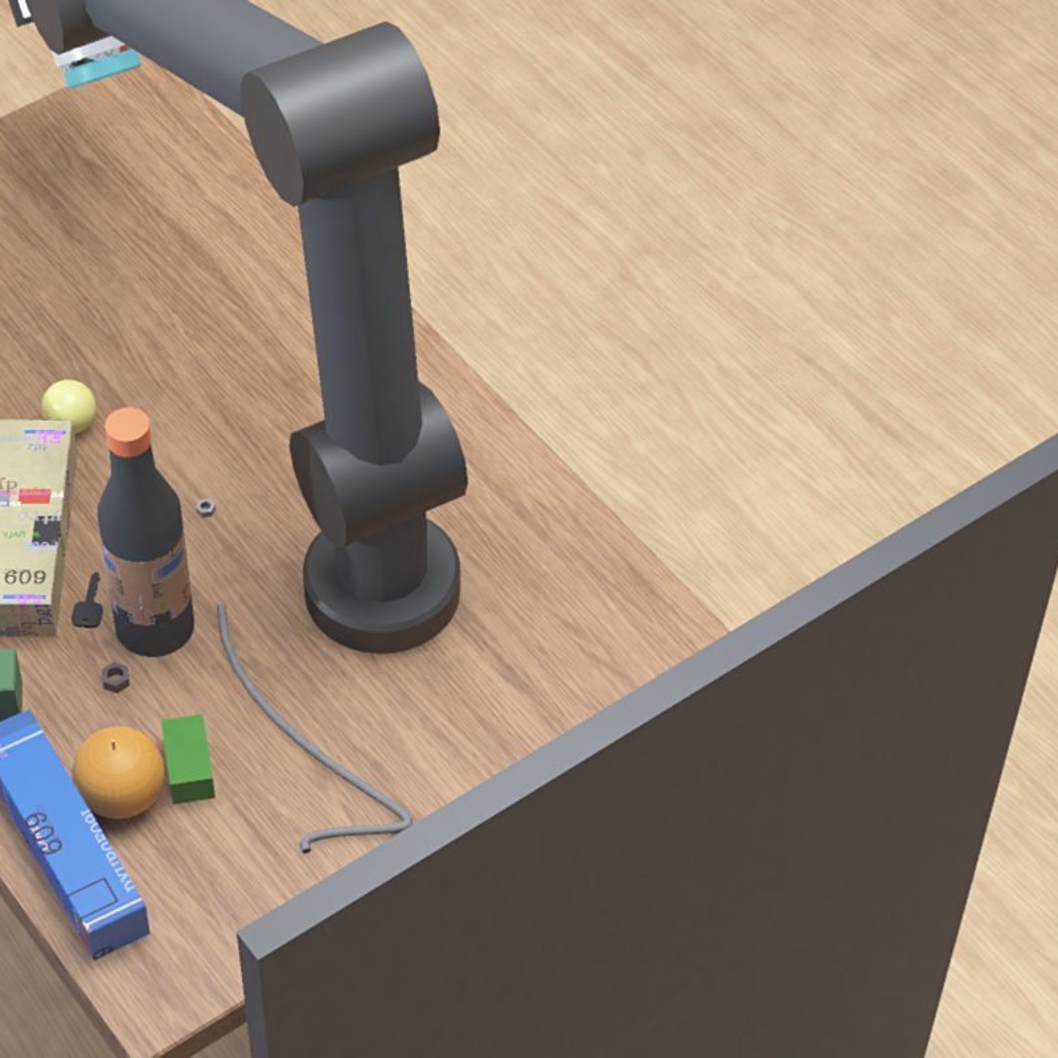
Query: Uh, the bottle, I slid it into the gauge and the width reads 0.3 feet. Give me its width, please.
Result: You said it's 0.3 feet.
